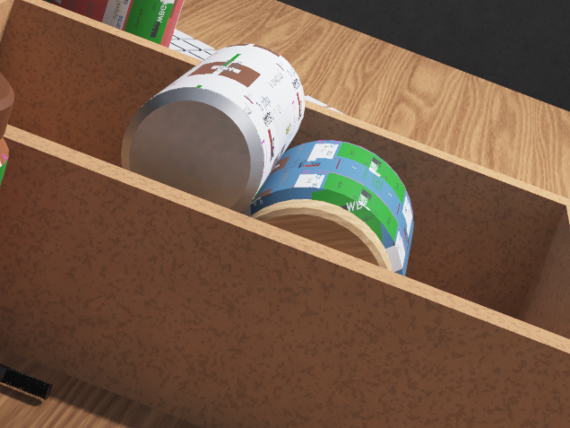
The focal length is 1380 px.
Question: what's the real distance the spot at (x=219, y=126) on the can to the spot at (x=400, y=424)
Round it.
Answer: 0.12 meters

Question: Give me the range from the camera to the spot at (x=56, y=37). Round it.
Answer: 0.65 meters

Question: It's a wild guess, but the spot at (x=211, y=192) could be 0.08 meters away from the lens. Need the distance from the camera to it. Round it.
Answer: 0.5 meters

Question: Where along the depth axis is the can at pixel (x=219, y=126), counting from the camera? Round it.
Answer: 0.49 meters

